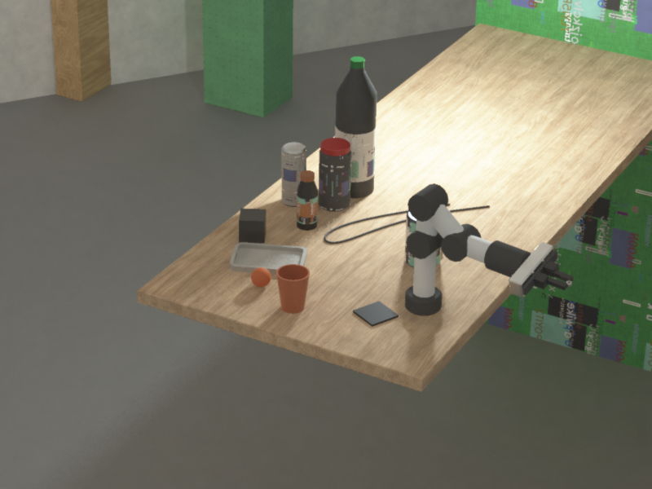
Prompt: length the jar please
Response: about 0.16 metres

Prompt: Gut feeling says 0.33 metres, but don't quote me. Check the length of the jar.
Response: about 0.16 metres

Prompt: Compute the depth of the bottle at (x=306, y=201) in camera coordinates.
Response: about 3.74 metres

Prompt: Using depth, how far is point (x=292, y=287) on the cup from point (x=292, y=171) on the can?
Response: about 0.45 metres

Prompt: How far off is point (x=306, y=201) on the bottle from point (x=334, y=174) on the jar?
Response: about 0.1 metres

